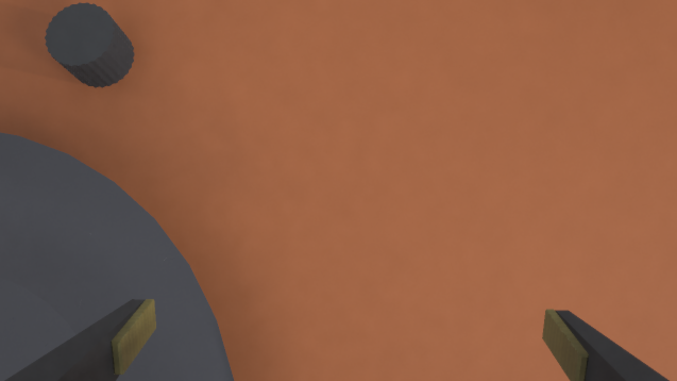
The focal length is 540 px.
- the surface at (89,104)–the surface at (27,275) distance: 0.07 metres
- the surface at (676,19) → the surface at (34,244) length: 0.261 metres
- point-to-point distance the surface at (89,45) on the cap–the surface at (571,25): 0.188 metres
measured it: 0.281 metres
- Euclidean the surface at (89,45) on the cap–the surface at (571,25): 0.281 metres
